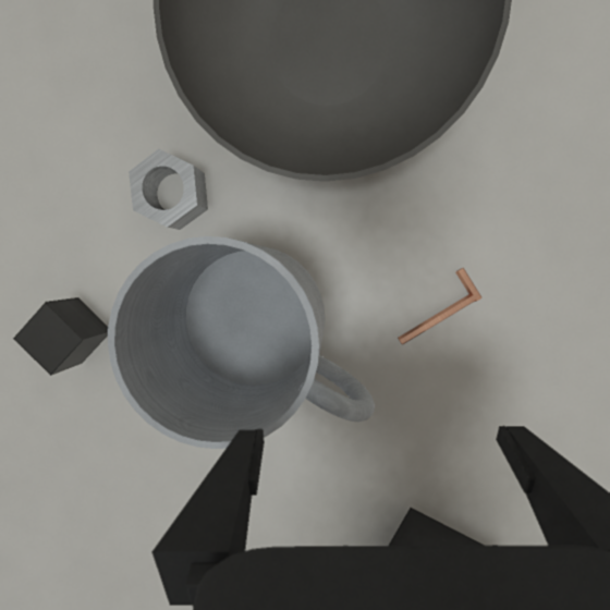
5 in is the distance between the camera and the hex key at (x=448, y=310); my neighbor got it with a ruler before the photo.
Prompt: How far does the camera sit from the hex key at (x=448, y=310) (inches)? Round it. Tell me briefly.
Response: 5 in.

